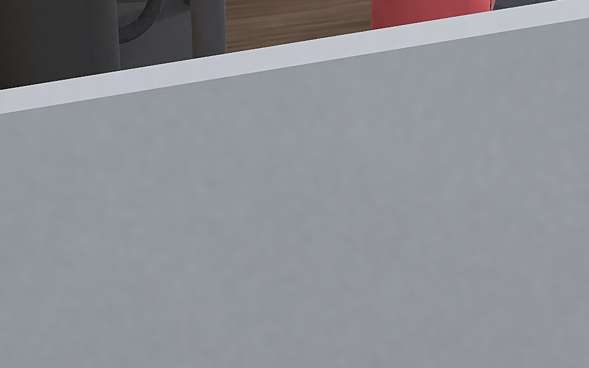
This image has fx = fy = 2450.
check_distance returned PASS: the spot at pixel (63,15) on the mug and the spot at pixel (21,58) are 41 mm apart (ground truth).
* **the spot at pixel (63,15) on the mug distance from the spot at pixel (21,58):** 41 mm.
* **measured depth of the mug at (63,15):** 1431 mm.
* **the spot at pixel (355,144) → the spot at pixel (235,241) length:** 68 mm.
